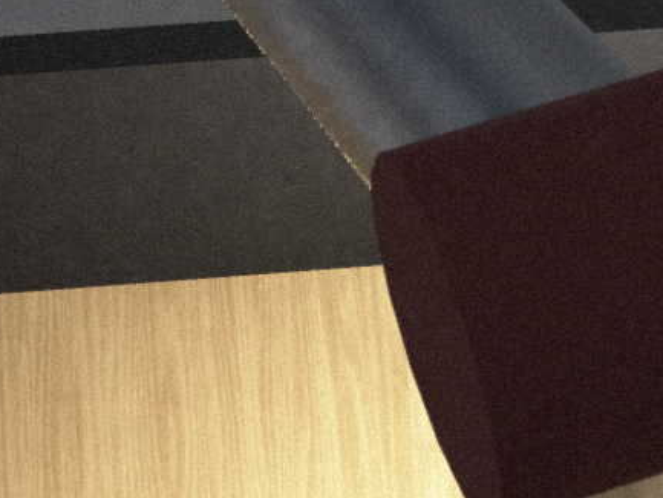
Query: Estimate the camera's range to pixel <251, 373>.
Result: Approximately 117.6 centimeters
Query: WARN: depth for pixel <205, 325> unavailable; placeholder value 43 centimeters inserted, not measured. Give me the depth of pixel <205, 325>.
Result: Approximately 118.8 centimeters
